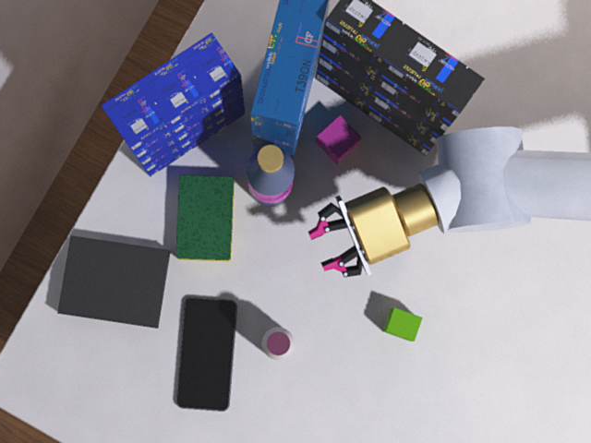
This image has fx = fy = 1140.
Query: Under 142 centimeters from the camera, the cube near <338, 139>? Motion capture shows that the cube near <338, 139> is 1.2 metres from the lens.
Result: Yes
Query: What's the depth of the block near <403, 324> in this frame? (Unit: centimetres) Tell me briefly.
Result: 118 centimeters from the camera.
